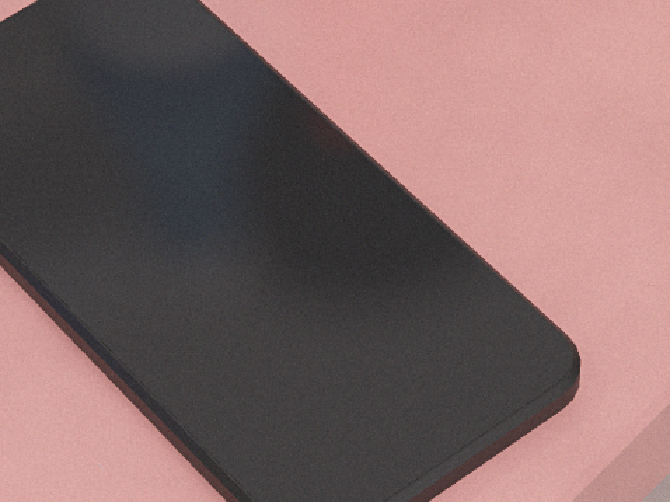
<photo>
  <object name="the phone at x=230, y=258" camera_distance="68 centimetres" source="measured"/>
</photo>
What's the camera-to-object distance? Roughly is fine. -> 68 centimetres
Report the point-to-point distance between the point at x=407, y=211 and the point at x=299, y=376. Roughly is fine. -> 5 centimetres
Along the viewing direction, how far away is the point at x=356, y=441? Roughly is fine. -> 65 centimetres
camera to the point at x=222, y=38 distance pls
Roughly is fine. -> 72 centimetres
